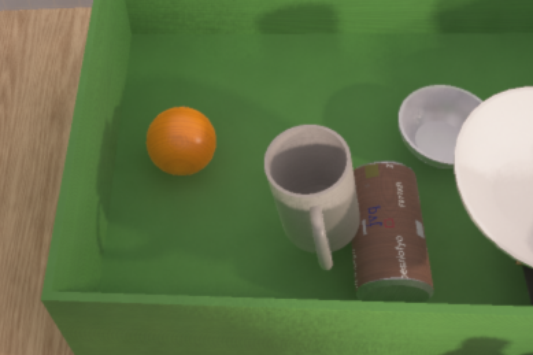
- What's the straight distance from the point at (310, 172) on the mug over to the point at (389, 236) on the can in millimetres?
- 89 millimetres
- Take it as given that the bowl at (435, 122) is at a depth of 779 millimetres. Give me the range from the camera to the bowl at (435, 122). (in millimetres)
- 779 millimetres
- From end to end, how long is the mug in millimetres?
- 117 millimetres
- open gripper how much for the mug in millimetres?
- 66 millimetres
